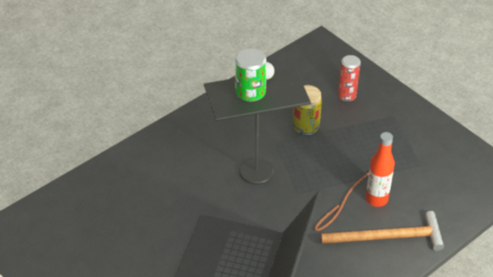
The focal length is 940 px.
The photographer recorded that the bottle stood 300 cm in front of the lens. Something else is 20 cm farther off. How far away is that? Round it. 320 cm
